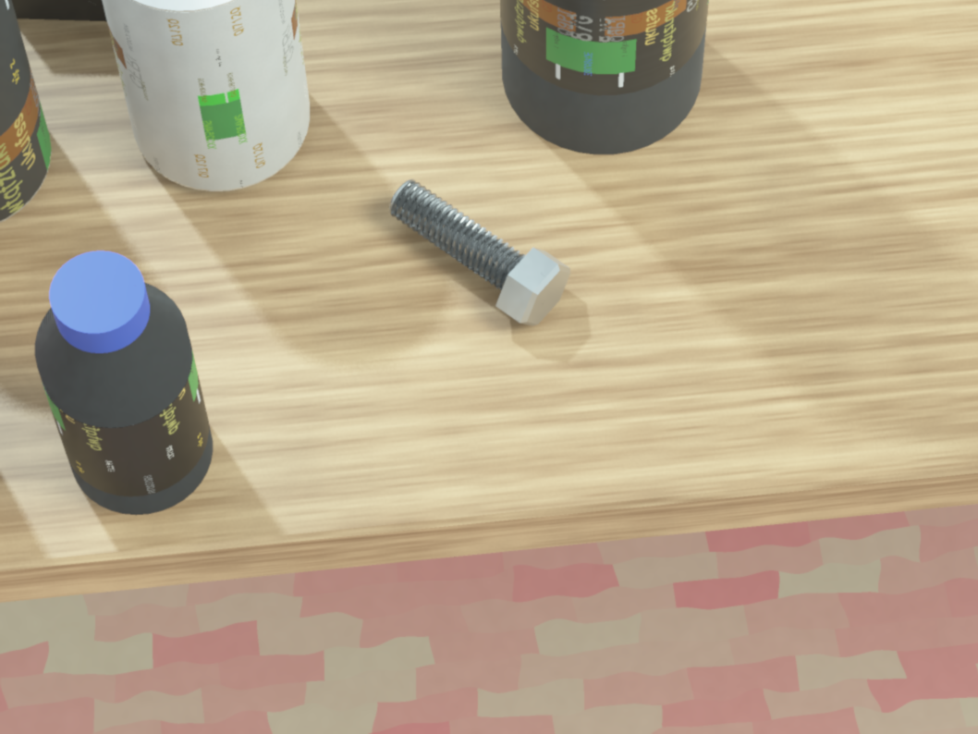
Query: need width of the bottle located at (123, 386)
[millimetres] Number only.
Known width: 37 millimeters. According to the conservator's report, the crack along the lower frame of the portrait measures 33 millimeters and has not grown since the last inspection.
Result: 37
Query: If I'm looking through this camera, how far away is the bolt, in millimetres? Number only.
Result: 766
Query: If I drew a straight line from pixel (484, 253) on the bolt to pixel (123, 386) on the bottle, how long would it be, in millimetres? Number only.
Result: 120
